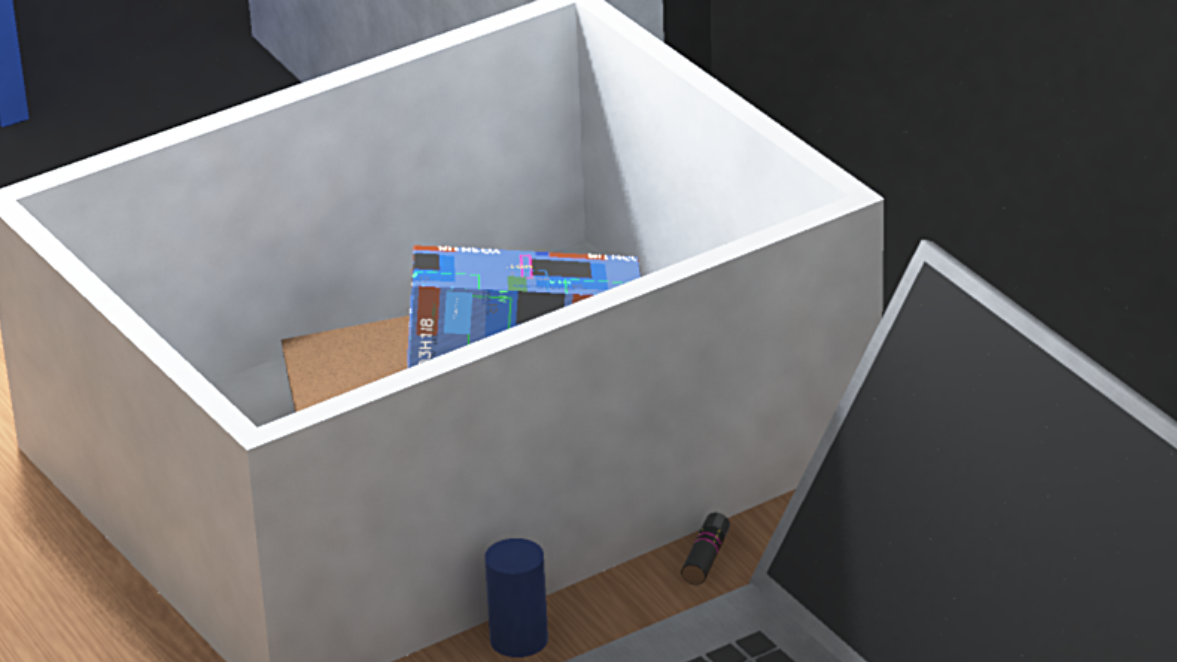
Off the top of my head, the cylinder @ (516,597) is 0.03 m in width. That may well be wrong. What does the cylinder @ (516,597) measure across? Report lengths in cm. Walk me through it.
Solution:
Depth: about 209.8 cm
Opposite edges: (487, 599), (546, 595)
Size in pixels = sqrt((546 - 487)^2 + (599 - 595)^2) = 59 px
Focal length: about 3940 px
Physical size = depth * size in pixels / focal length = 209.8 * 59 / 3940 = 3.1 cm
